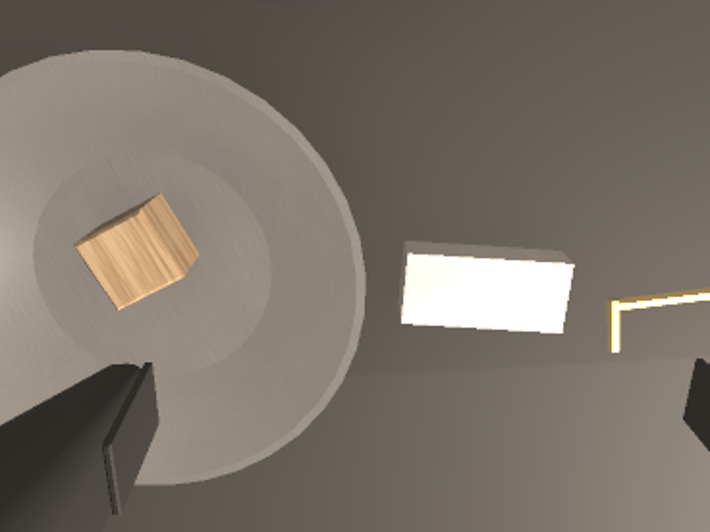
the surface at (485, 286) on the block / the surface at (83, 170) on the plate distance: 14 cm.
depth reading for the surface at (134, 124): 21 cm.
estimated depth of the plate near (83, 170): 22 cm.
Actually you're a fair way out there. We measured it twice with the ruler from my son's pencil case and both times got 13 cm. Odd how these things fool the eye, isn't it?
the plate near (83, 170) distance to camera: 13 cm.
